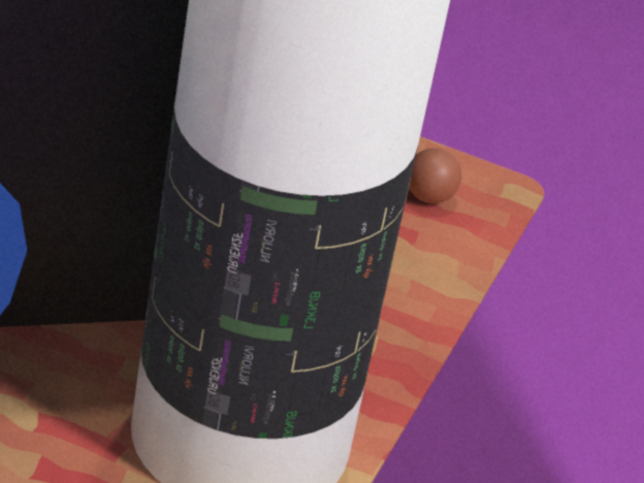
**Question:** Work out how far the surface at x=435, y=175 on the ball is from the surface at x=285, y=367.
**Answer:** about 9 in

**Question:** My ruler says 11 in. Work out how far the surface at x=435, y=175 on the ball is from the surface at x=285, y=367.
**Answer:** 11 in

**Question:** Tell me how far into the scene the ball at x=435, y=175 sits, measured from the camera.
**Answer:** about 48.7 in

